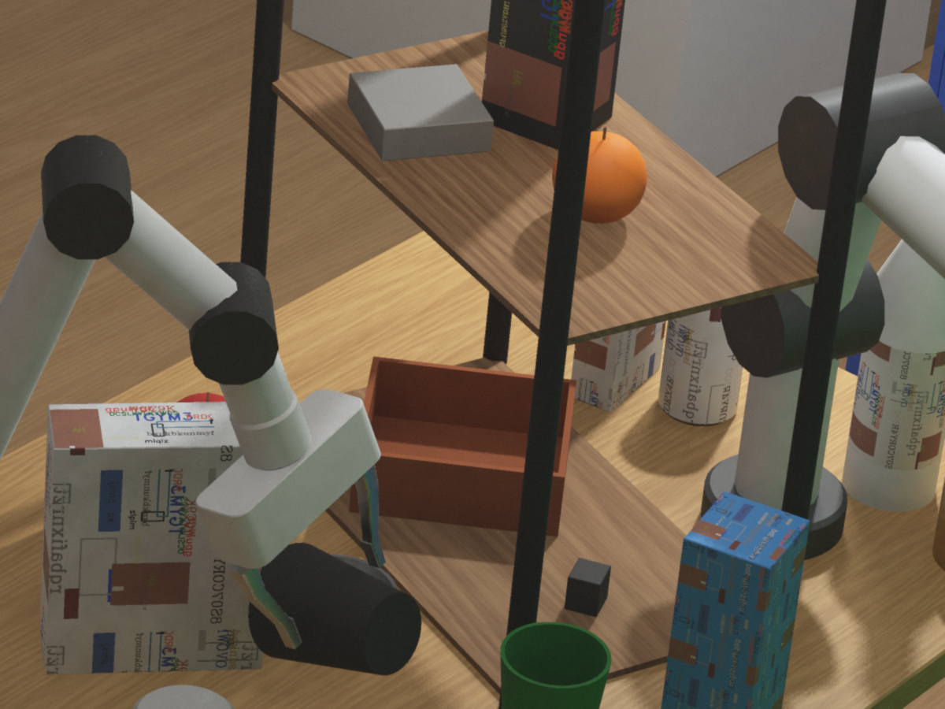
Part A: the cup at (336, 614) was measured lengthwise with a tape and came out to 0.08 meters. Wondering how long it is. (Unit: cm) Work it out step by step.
Actual size = 8.0 cm (as stated)
No estimate is needed, so the answer is 8.0 cm.
